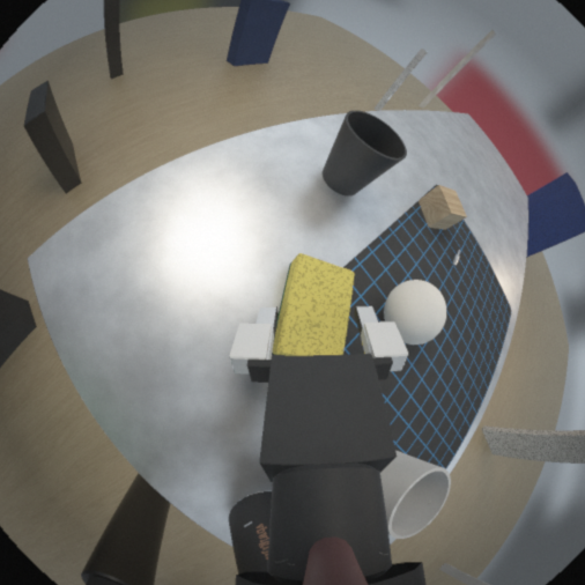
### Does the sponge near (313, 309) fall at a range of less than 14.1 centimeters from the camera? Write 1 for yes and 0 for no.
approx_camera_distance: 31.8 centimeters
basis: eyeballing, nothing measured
0.

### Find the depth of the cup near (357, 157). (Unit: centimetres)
20.7 centimeters.

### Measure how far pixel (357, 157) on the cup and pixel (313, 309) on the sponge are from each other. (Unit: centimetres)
15.6 centimeters.

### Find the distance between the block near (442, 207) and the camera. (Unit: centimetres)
28.4 centimeters.

